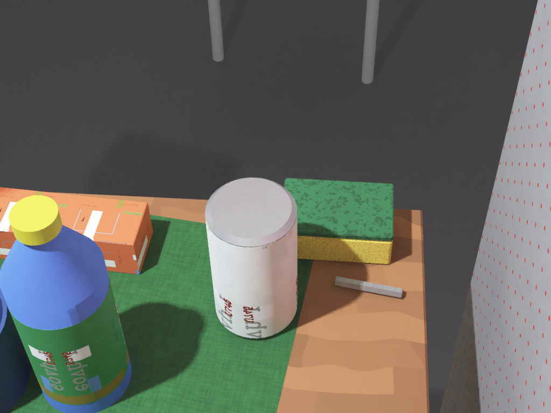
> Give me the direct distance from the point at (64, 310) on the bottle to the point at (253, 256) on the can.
13.5 cm.
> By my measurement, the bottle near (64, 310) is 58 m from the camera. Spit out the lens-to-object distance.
About 57.5 cm, going by the photo. Is 58 m a typo?
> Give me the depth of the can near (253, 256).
63.2 cm.
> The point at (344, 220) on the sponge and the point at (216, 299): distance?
12.7 cm.
